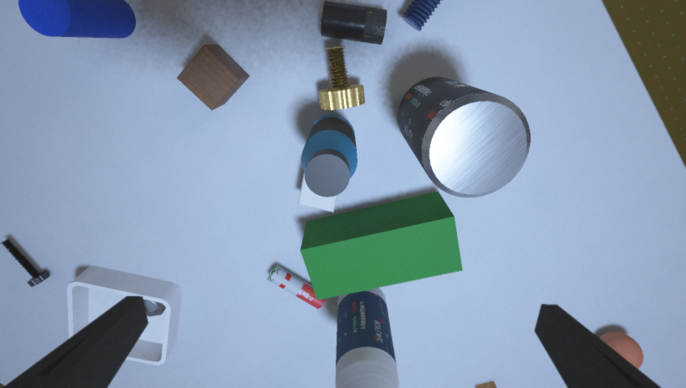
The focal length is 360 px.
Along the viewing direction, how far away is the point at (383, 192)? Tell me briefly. 14.2 in.
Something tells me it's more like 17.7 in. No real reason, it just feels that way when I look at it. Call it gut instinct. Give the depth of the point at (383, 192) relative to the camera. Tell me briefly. Somewhere near 14.2 in.
